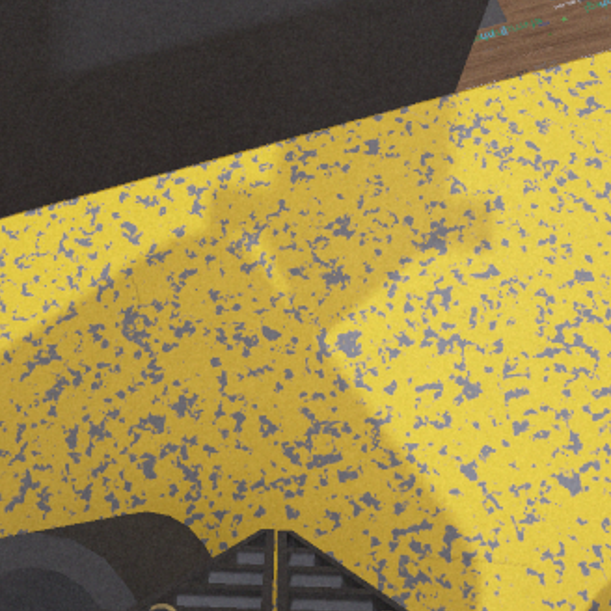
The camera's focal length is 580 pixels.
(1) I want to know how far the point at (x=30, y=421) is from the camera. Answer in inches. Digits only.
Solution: 8
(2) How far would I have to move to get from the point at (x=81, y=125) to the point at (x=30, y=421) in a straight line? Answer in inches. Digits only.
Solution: 19
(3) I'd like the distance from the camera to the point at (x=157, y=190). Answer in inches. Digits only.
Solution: 9
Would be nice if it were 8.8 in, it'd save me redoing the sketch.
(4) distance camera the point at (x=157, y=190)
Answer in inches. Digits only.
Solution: 9
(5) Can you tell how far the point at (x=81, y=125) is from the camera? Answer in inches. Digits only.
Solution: 23.7
